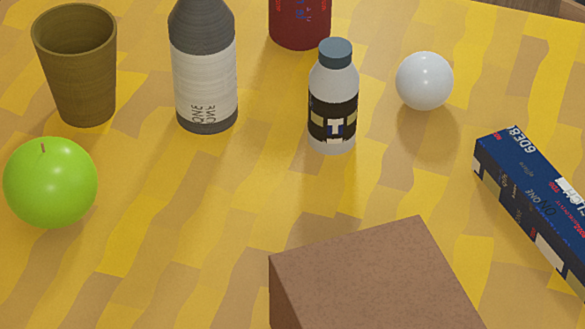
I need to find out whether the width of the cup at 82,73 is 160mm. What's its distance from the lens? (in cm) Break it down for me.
True size ≈ 6.6 cm
Opposite edges: (41, 65), (115, 65)
Size in the image = 115 - 41 = 74 px
Focal length ≈ 1140 px
Depth = focal length × true size / size in the image = 1140 × 6.6 / 74 = 101.7 cm
